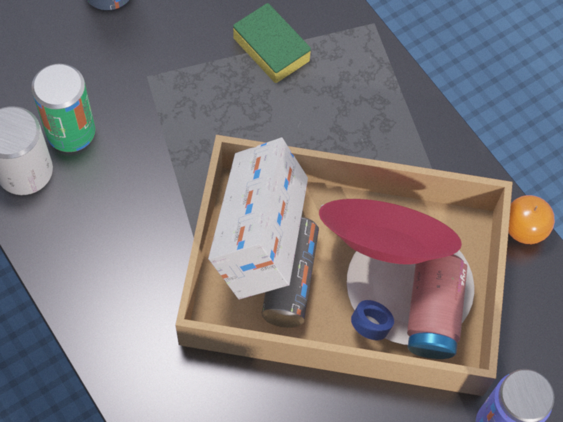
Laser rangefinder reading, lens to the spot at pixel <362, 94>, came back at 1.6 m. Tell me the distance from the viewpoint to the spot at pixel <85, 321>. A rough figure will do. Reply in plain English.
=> It's 1.4 m away.
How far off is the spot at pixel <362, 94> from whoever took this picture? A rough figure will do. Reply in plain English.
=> You said it's 1.6 m.
